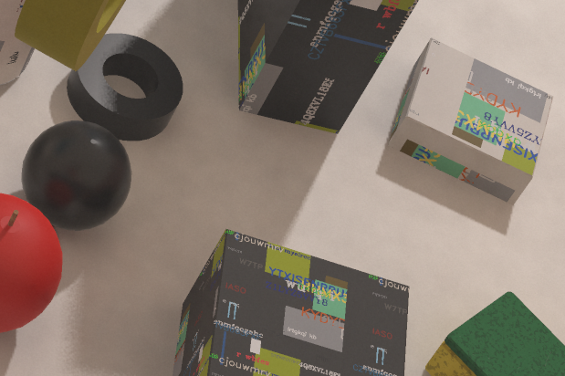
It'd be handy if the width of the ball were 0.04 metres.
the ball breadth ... 0.06 metres
